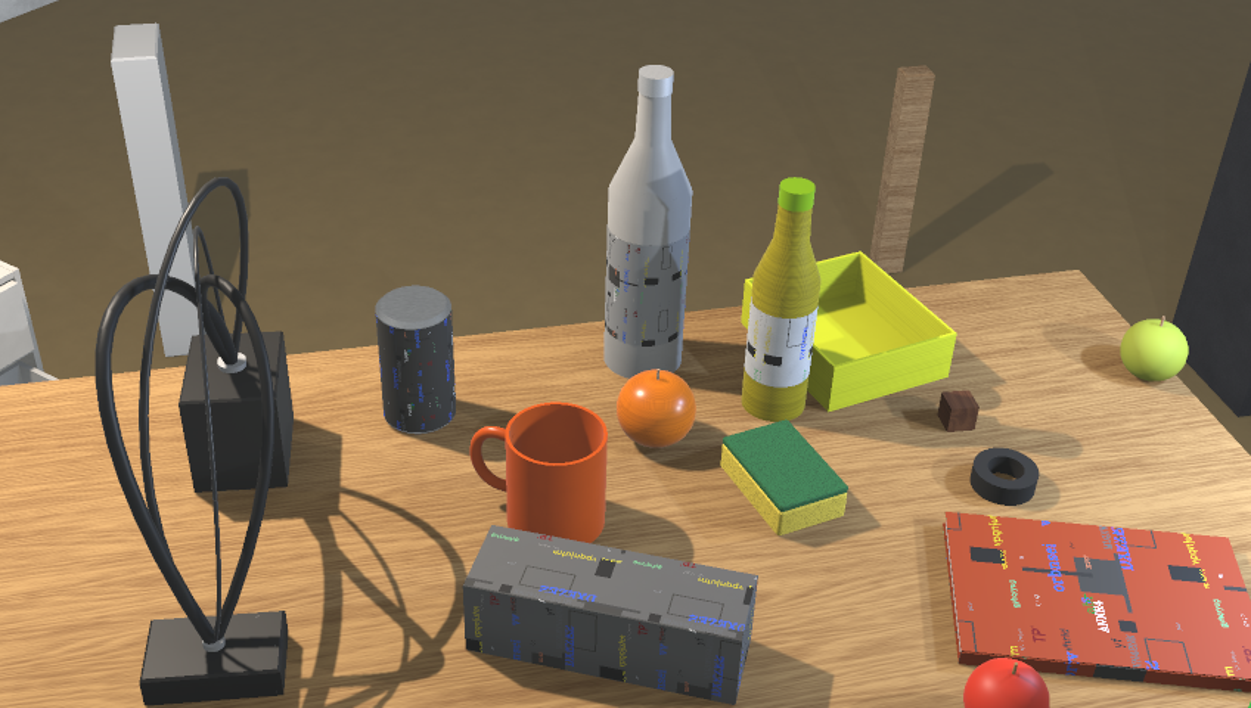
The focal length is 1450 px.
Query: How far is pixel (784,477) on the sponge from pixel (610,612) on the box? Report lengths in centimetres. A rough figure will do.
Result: That's roughly 25 cm.
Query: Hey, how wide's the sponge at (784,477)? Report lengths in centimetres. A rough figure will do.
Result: Somewhere near 7 cm.
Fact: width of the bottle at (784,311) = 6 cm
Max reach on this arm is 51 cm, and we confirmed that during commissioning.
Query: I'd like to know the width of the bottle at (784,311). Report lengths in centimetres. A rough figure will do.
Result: 6 cm
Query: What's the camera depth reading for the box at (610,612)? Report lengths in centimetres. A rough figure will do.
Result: It's 105 cm away.
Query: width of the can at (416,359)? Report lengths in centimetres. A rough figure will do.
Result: 6 cm wide.
